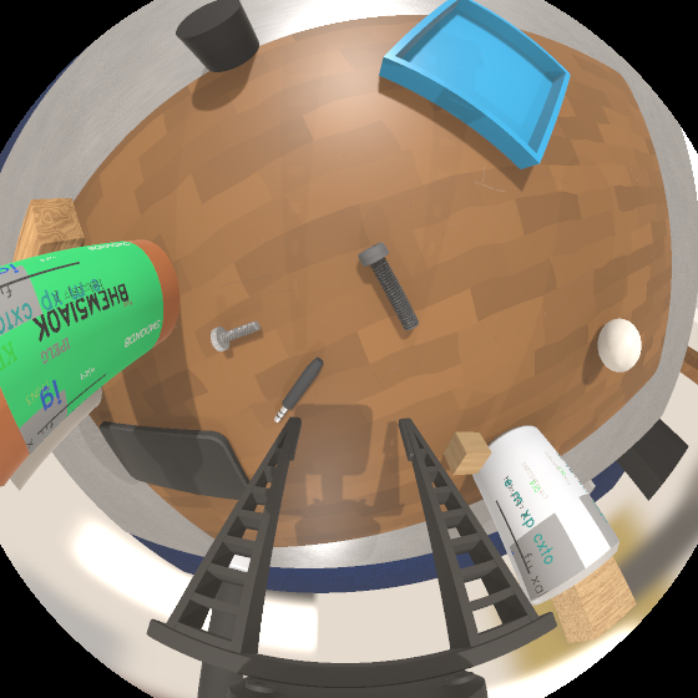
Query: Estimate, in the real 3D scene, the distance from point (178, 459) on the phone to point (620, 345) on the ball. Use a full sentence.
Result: In the real scene, point (178, 459) on the phone and point (620, 345) on the ball are separated by 32.8 cm, point to point.
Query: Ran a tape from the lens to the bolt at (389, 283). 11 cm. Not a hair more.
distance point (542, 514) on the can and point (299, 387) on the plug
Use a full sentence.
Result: As the crow flies, point (542, 514) on the can to point (299, 387) on the plug is 17 cm.
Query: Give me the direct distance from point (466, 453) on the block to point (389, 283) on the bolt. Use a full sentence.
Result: In the real scene, point (466, 453) on the block and point (389, 283) on the bolt are separated by 11.9 cm, point to point.
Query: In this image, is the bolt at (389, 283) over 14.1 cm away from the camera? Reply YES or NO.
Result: NO
